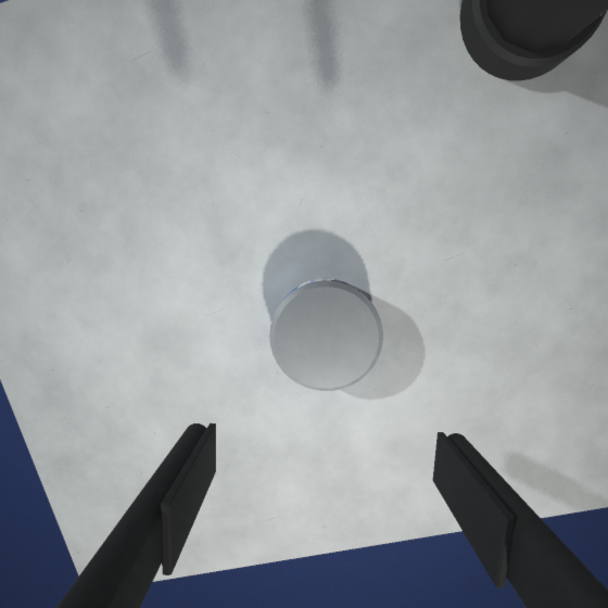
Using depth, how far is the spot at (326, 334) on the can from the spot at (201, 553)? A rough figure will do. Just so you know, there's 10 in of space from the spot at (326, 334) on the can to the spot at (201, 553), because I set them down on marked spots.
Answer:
10 in
